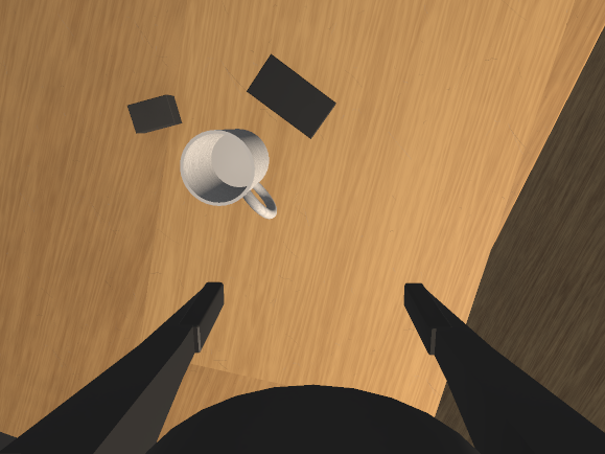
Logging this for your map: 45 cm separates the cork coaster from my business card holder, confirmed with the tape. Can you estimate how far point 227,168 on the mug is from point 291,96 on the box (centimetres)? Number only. 12.3
